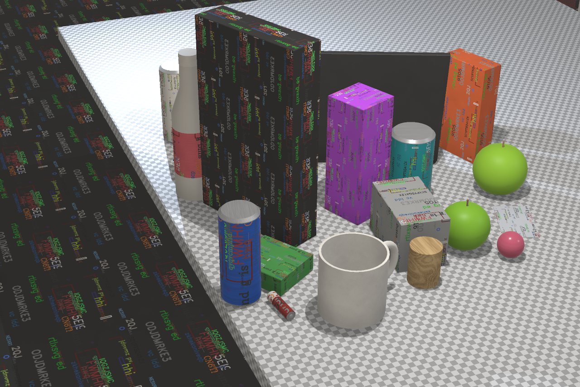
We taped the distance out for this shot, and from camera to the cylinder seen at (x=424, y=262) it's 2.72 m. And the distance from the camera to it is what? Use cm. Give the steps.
Distance from the camera ≈ 272.0 cm (from the question)
No estimate is needed, so the answer is 272.0 cm.
